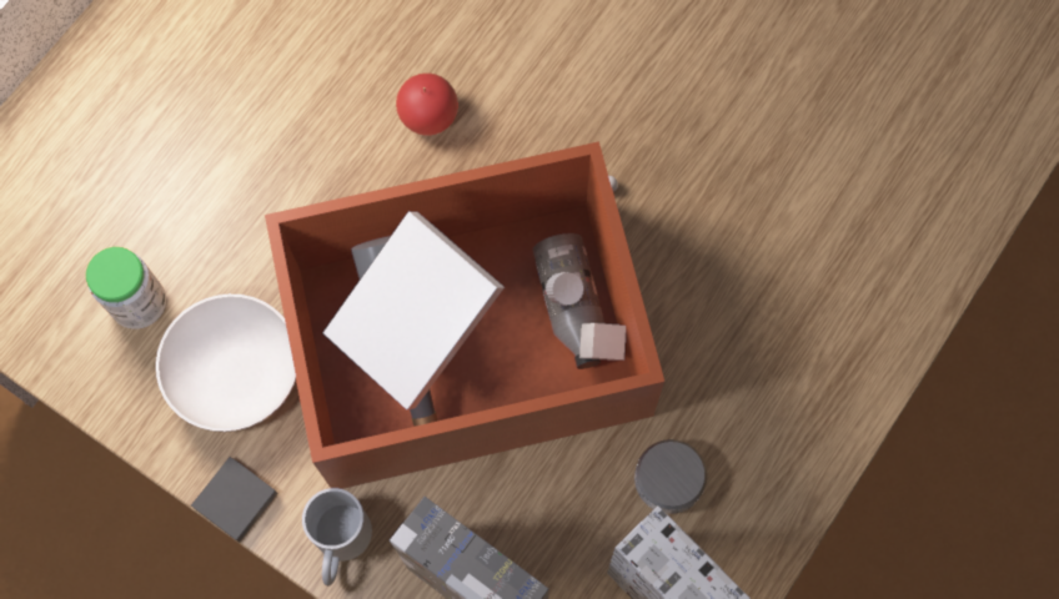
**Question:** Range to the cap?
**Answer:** 1.76 m

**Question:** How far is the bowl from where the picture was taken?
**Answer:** 1.84 m

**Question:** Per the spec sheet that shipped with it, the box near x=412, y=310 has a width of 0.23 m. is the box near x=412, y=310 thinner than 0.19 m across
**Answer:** No

